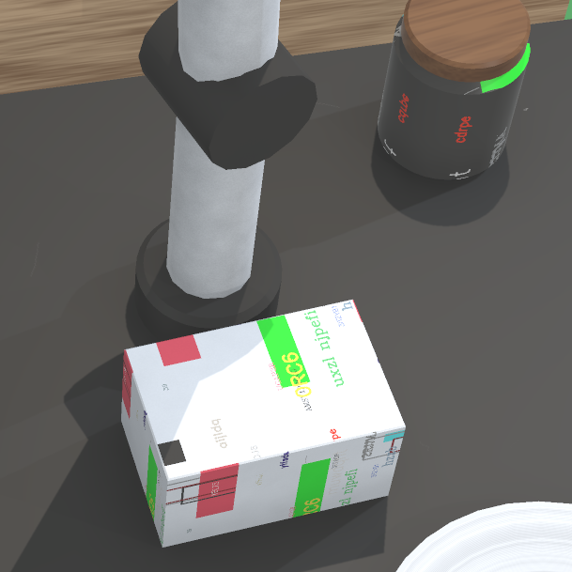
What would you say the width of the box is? 137 mm
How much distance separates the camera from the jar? 1148 mm
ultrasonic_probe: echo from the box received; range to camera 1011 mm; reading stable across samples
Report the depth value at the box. 1011 mm
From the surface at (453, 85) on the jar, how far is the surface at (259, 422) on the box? 229 mm
